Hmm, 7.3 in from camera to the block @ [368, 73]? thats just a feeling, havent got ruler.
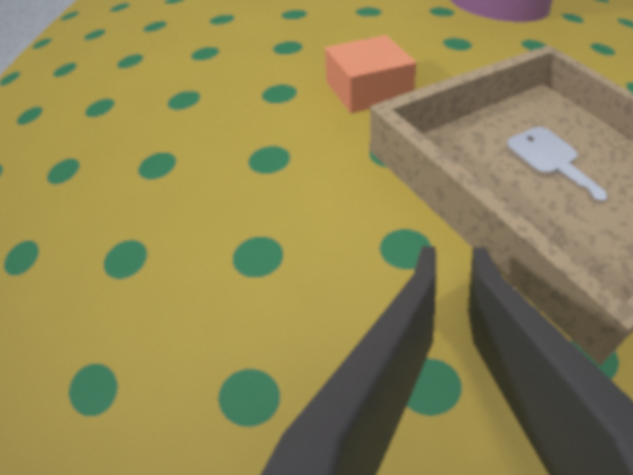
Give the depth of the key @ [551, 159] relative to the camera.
7.2 in
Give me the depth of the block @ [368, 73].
8.3 in
